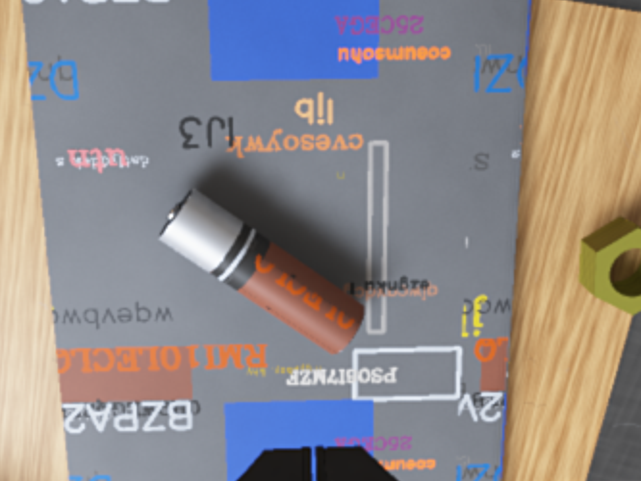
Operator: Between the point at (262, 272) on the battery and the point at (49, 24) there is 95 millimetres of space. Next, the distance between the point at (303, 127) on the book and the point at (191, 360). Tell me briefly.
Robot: 85 millimetres
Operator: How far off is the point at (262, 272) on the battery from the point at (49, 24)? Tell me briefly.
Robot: I get 95 millimetres.
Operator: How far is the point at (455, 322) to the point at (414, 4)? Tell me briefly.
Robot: It comes to 102 millimetres.
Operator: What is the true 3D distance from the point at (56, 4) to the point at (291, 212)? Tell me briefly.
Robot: Straight line: 92 millimetres.
